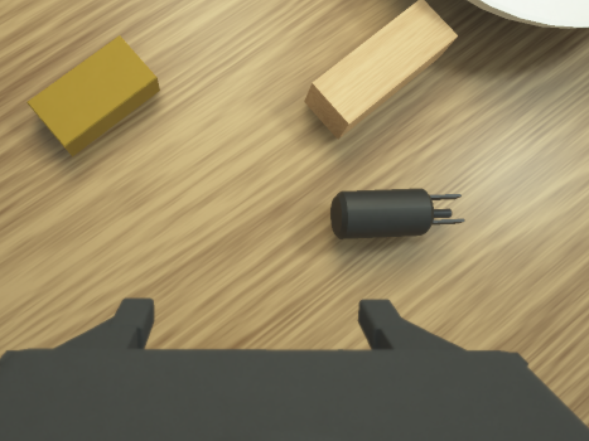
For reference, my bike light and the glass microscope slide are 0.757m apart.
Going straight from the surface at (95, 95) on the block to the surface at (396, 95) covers 0.165m.
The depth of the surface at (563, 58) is 0.32m.
